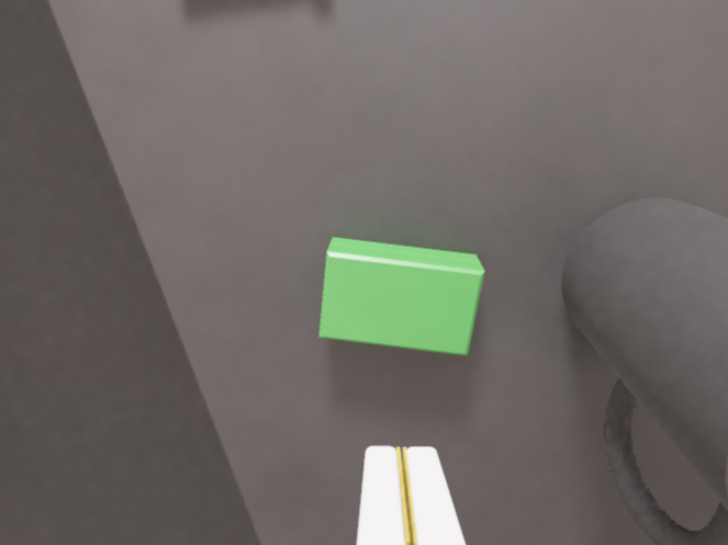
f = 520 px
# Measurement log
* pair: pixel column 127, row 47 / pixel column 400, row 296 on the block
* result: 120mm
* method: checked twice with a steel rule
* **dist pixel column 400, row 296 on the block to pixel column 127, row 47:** 120mm
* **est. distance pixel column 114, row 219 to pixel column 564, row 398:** 981mm
